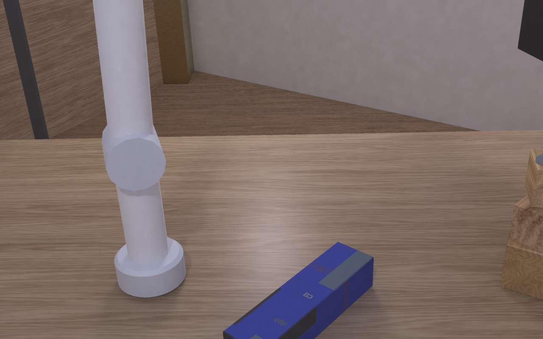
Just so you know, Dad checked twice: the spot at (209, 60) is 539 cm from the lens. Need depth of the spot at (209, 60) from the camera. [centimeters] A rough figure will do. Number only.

539

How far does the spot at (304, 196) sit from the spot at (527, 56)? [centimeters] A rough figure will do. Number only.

320

